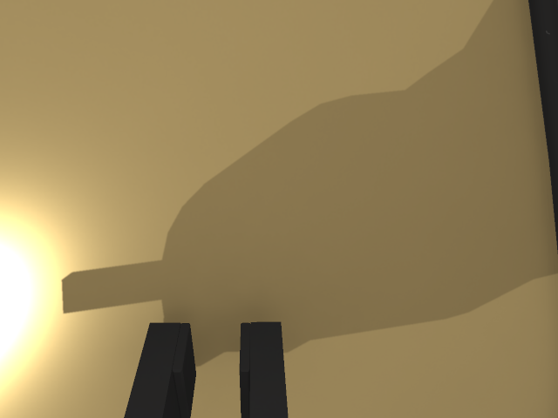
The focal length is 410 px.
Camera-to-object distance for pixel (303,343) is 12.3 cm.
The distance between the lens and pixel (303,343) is 12.3 cm.
